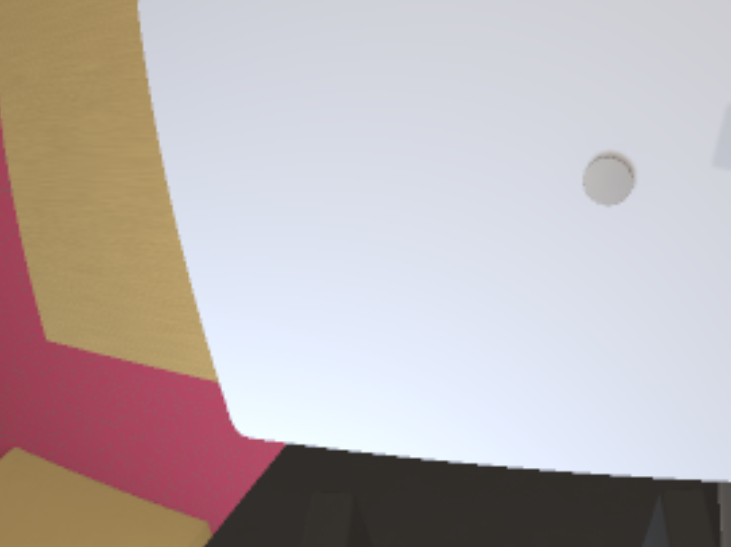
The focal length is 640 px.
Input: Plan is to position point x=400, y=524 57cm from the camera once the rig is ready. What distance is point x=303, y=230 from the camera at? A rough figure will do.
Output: 35cm
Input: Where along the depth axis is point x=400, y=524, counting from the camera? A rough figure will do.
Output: 76cm
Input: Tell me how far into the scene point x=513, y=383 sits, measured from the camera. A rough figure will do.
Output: 33cm
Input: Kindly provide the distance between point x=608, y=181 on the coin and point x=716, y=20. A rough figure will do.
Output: 9cm
